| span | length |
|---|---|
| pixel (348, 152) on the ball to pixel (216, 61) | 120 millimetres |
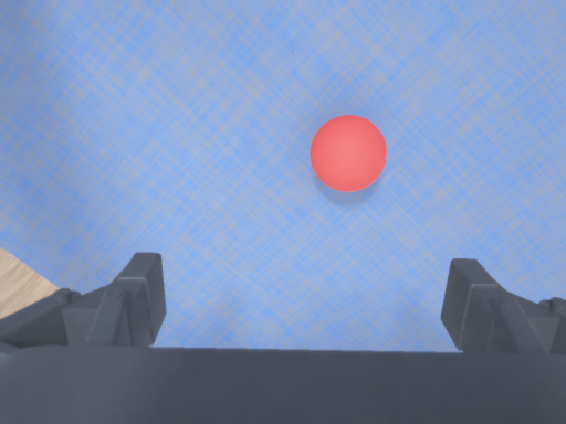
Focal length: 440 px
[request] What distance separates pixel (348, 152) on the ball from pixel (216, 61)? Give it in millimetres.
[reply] 120 millimetres
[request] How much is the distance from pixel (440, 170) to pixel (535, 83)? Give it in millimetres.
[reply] 91 millimetres
